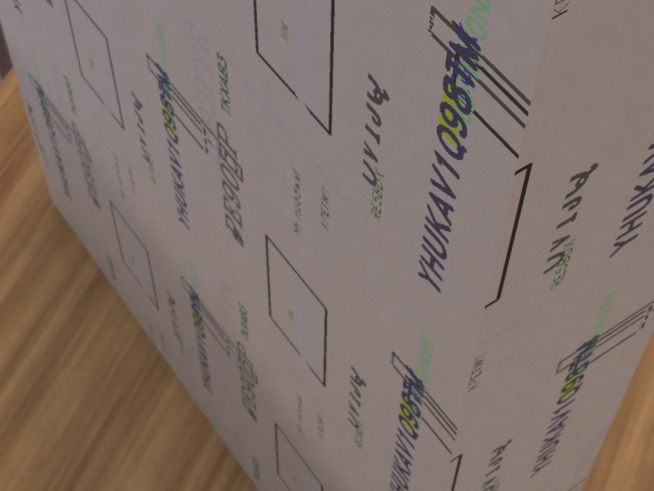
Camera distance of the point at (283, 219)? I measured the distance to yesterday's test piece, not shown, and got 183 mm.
244 mm.

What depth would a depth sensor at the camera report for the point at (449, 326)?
201 mm.

